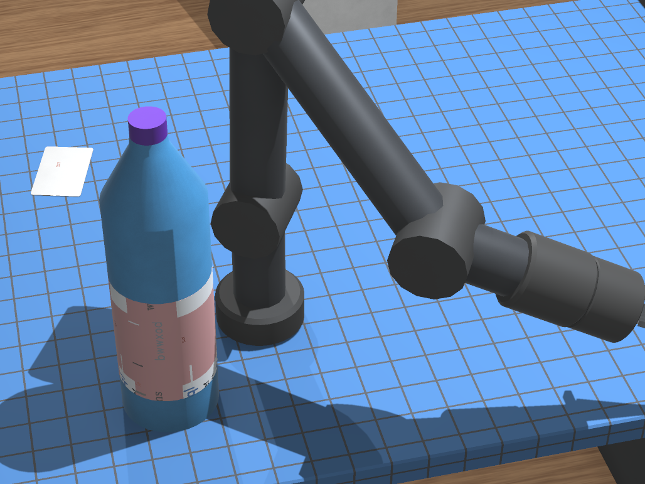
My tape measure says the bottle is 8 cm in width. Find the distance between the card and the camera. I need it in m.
The camera is 1.477 m from the card.

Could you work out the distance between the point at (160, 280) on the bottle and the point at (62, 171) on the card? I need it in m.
0.412 m

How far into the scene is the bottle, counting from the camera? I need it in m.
It's 1.095 m away.

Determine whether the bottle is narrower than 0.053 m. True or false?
false

